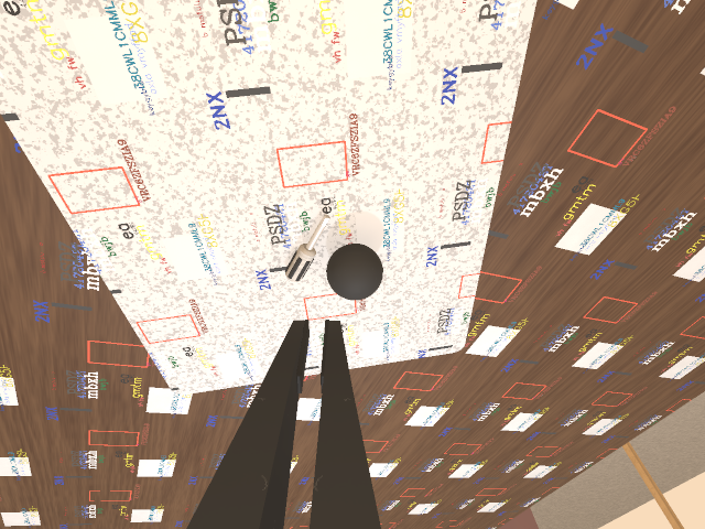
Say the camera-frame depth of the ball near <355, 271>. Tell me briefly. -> The depth is 40.4 cm.
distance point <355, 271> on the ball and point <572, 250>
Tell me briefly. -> approx 27.3 cm
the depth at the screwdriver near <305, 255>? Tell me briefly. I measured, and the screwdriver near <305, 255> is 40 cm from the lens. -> Depth: 40 cm.
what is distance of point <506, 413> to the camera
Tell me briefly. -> That's 72 cm.
